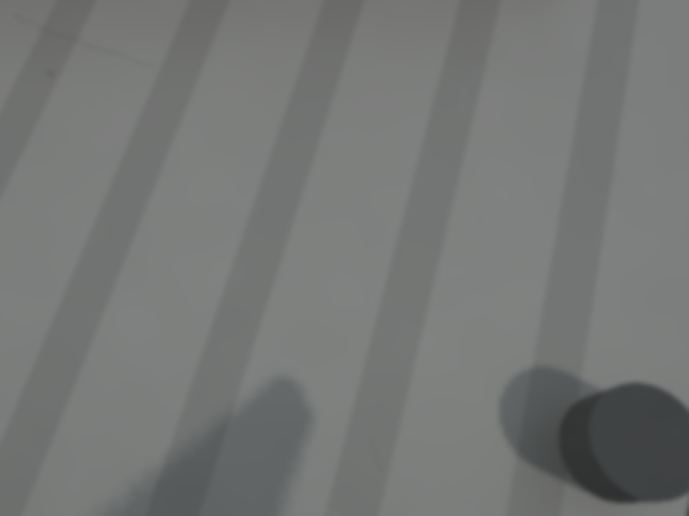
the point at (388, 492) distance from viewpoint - 16cm
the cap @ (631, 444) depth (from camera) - 16cm
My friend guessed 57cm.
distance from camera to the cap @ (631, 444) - 16cm
